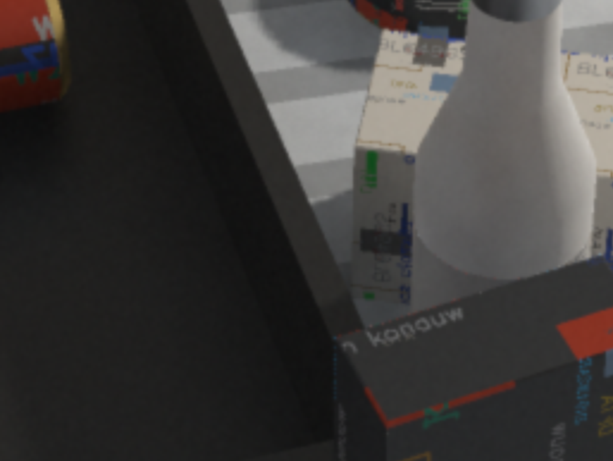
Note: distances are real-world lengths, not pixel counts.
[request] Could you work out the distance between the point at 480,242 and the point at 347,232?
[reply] About 19.3 cm.
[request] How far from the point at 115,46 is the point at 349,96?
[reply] Around 9.7 cm, point to point.
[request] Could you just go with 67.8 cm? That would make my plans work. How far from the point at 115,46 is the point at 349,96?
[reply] 9.7 cm or so.
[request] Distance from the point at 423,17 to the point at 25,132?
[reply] roughly 16.5 cm
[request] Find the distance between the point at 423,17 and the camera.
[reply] Estimated at 137.4 cm.
